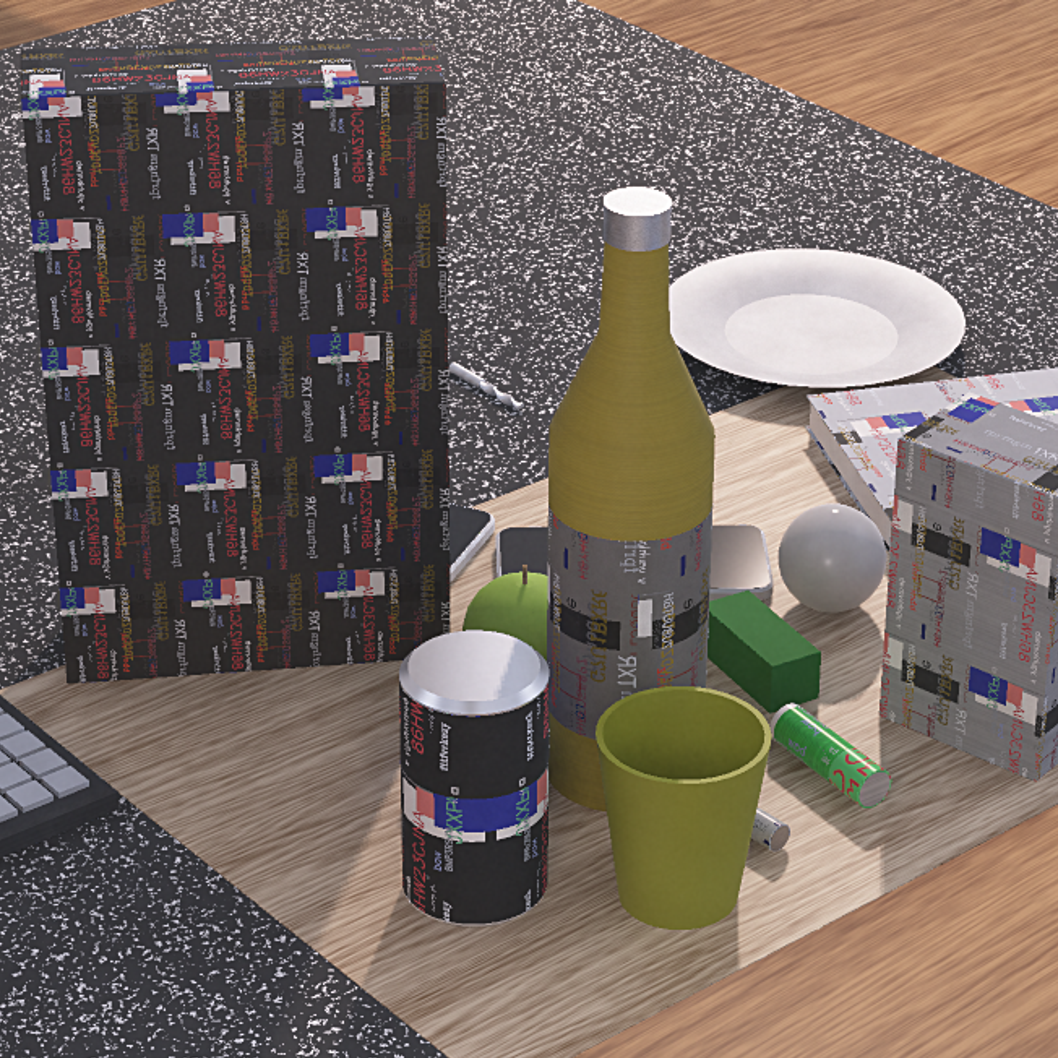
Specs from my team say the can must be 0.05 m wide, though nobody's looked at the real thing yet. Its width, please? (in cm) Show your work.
Distance from the camera ≈ 150.1 cm
Edge pixels: (401, 779), (547, 779)
Span in the image = 547 − 401 = 146 px
Focal length ≈ 3400 px
Real span = distance from the camera × span in the image / focal length = 150.1 × 146 / 3400 = 6.4 cm
